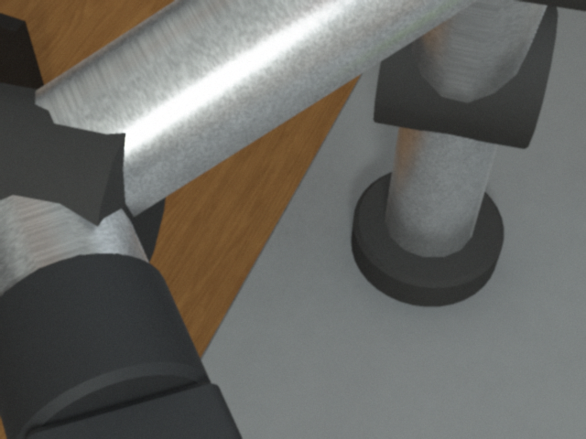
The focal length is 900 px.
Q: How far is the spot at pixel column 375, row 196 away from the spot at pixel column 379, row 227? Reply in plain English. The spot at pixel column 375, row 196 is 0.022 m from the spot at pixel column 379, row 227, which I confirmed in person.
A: The 3D distance between the spot at pixel column 375, row 196 and the spot at pixel column 379, row 227 comes to 0.022 m.
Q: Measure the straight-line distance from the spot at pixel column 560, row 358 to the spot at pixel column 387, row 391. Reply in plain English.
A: Taking depth into account, the spot at pixel column 560, row 358 and the spot at pixel column 387, row 391 are 0.096 m apart.
